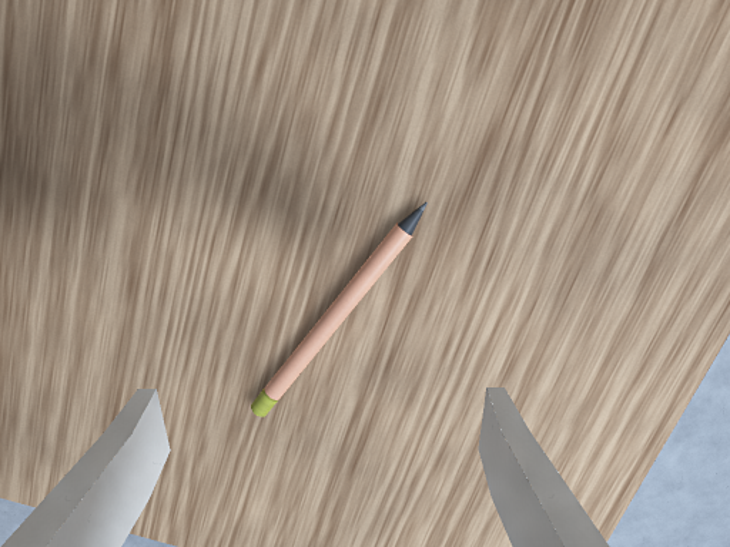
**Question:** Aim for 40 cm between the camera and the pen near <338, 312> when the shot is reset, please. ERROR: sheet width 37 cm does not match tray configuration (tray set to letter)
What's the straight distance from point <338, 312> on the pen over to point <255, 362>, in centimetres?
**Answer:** I get 4.9cm.

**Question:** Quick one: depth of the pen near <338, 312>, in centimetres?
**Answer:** Somewhere near 21.7cm.

